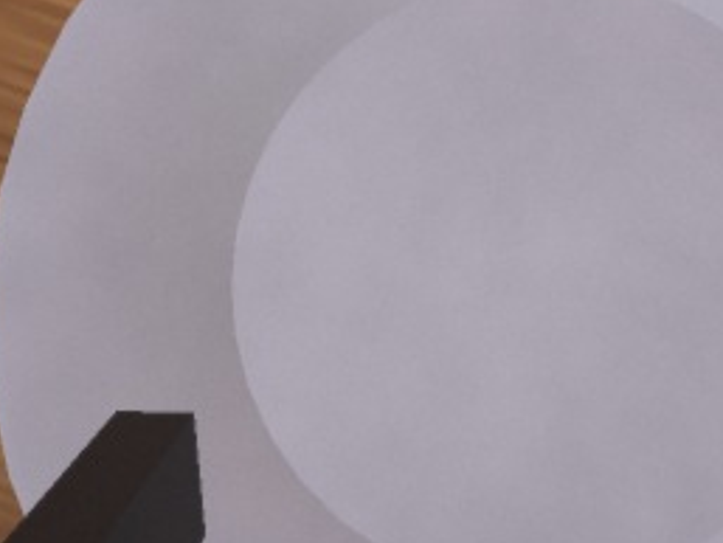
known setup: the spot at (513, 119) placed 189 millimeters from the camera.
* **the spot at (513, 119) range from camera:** 189 millimeters
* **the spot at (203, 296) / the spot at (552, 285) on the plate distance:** 60 millimeters
